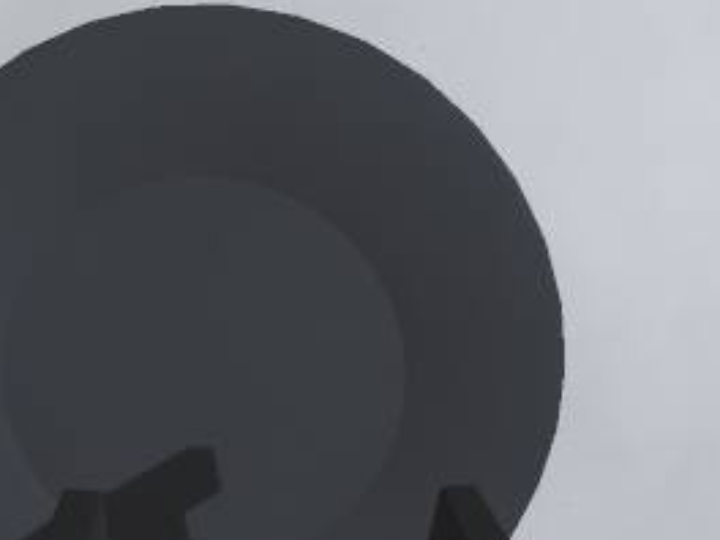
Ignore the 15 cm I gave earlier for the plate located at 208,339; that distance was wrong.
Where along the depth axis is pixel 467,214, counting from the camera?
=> ~16 cm.
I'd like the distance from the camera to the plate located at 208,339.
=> ~16 cm.
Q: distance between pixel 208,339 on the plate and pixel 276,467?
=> ~4 cm.
